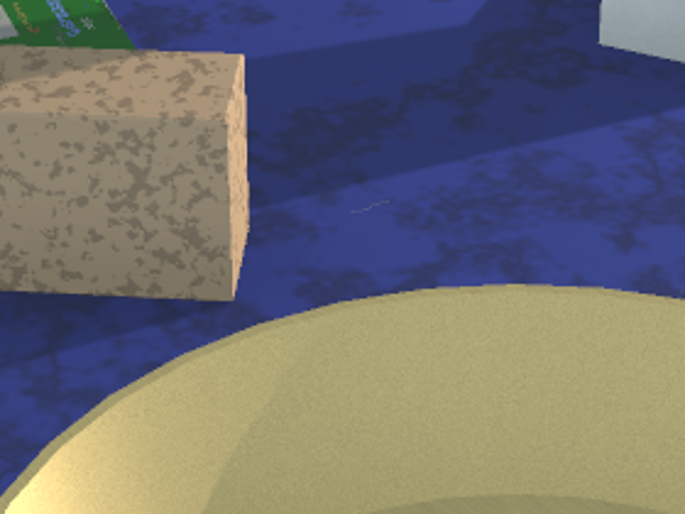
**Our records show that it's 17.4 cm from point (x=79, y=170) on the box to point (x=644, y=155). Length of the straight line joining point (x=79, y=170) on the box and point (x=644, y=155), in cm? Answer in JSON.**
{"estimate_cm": 17.4}

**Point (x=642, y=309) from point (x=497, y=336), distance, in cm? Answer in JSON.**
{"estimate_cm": 3.4}

